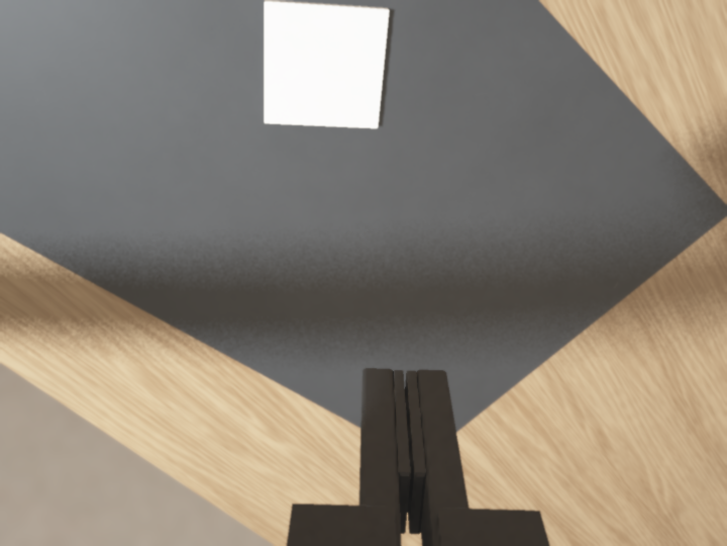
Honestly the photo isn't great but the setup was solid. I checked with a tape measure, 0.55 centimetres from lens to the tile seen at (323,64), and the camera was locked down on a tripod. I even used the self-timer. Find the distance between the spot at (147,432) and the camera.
49.9 centimetres
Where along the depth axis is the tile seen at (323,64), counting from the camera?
About 34.9 centimetres, going by the photo. Is 0.55 centimetres a typo?
